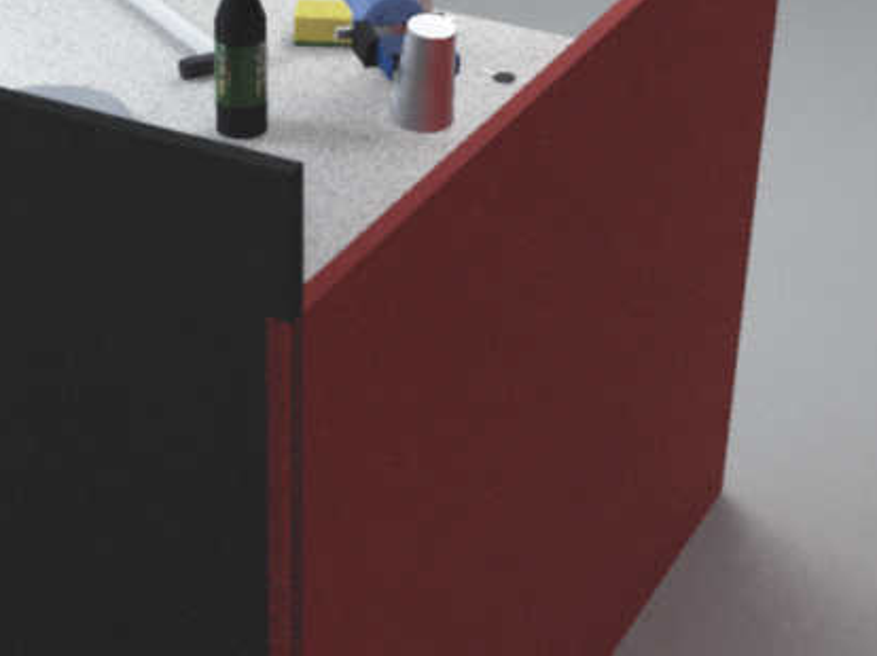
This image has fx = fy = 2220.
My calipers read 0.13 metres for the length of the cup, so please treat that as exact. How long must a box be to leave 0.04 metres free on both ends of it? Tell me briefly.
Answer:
It works out to 0.21 metres.
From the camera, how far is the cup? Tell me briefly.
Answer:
The cup is at a depth of 2.45 metres.
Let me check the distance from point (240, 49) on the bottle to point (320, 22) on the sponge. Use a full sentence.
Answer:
The 3D distance between point (240, 49) on the bottle and point (320, 22) on the sponge comes to 0.32 metres.
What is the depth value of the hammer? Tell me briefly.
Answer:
The hammer sits 3.12 metres from the camera.
